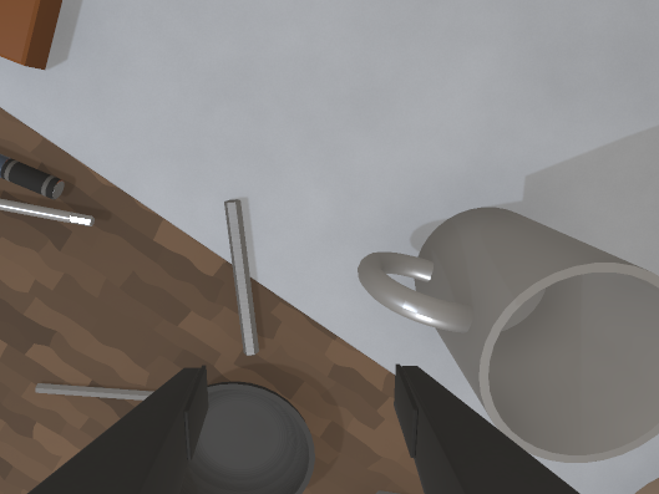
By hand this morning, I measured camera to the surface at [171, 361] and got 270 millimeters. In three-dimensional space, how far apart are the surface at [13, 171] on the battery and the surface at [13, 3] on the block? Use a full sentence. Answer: The distance from the surface at [13, 171] on the battery to the surface at [13, 3] on the block is 76 millimeters.
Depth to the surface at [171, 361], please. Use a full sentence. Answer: The depth of the surface at [171, 361] is 270 millimeters.
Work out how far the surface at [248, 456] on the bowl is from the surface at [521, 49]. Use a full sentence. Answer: A straight line from the surface at [248, 456] on the bowl to the surface at [521, 49] would be 261 millimeters long.
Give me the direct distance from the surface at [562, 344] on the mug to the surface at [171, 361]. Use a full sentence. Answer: The straight-line distance between the surface at [562, 344] on the mug and the surface at [171, 361] is 201 millimeters.
